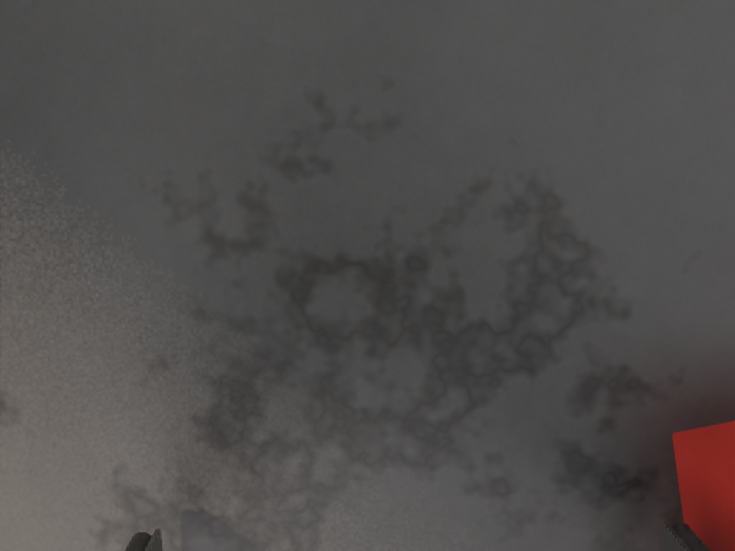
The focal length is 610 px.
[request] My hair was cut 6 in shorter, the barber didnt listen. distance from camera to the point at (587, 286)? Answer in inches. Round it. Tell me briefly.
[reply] About 4 in.
